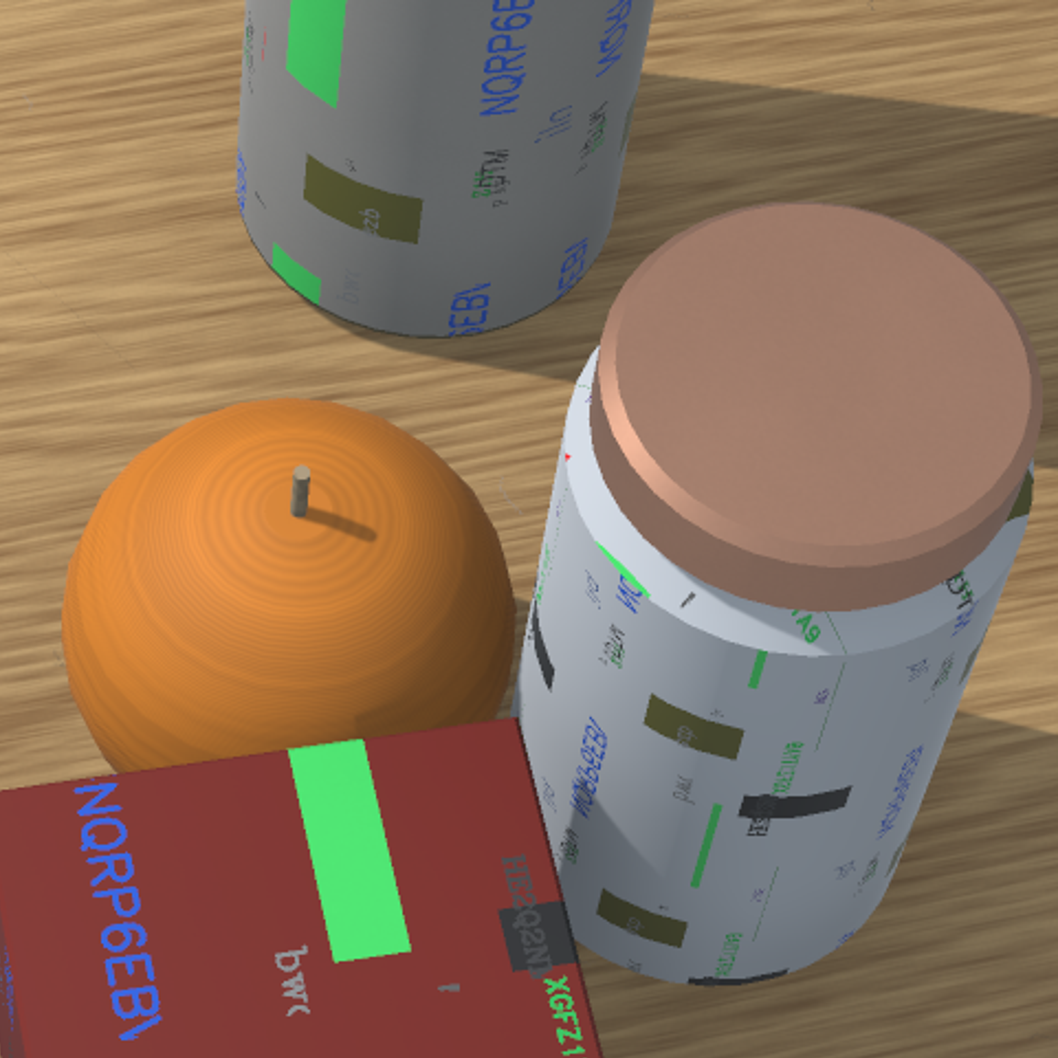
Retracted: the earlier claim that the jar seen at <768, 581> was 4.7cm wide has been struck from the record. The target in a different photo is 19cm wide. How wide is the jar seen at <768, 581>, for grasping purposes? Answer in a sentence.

The jar seen at <768, 581> measures 6.2cm across.

